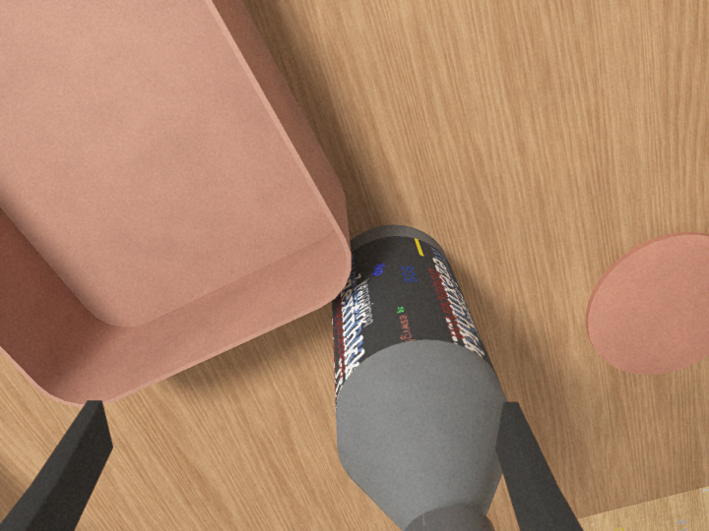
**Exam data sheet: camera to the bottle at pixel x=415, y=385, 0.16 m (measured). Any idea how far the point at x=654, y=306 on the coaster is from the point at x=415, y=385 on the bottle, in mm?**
164 millimeters

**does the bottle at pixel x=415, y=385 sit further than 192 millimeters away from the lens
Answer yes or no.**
no

